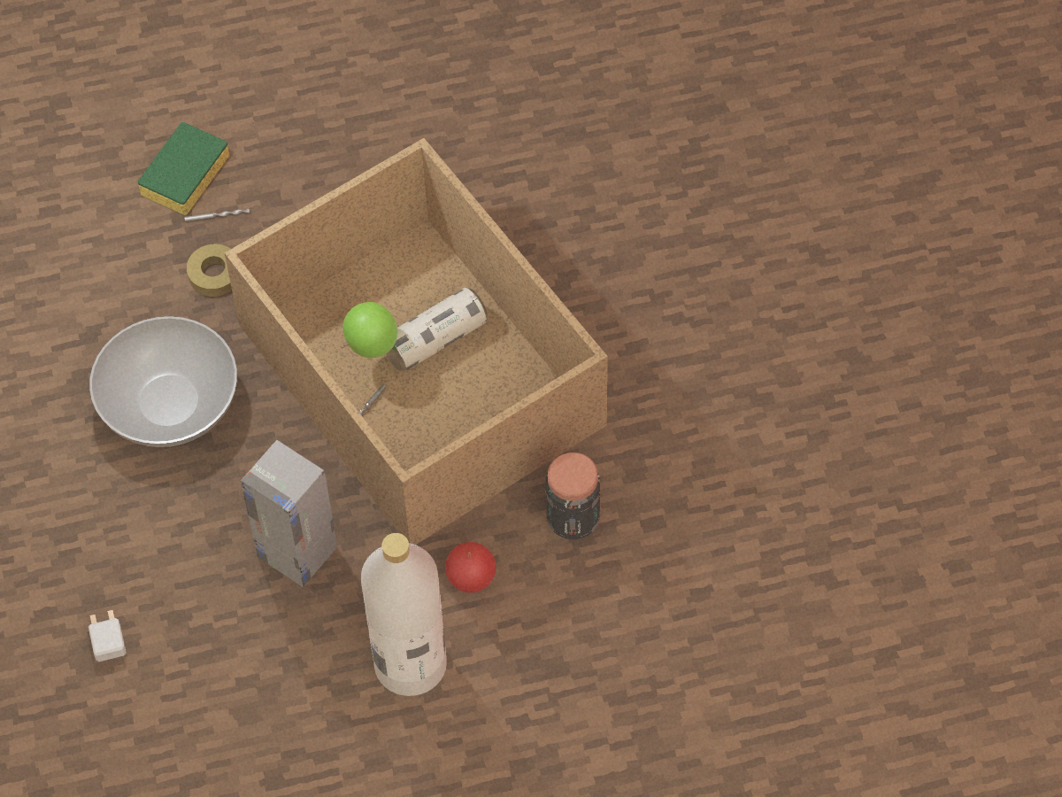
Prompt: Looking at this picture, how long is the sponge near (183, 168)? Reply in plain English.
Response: The longest visible dimension of the sponge near (183, 168) is 0.4 ft.

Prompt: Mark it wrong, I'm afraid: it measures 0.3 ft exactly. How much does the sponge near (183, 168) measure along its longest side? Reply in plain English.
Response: The overall length of the sponge near (183, 168) works out to 0.3 ft.

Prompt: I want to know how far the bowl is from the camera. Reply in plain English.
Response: The camera is separated from the bowl by 9.2 ft.

